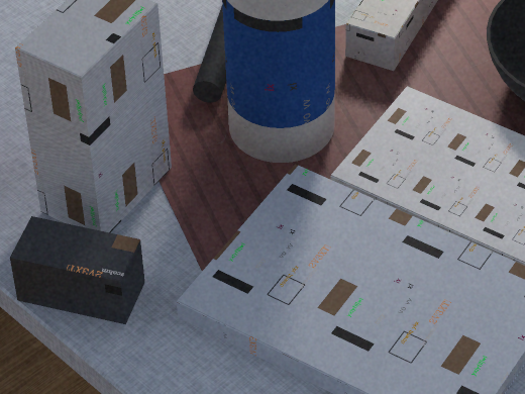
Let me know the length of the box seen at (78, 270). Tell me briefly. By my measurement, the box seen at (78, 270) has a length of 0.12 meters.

The longest visible dimension of the box seen at (78, 270) is 0.12 meters.

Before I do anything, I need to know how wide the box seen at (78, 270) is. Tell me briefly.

The span of the box seen at (78, 270) from edge to edge is 0.08 meters.

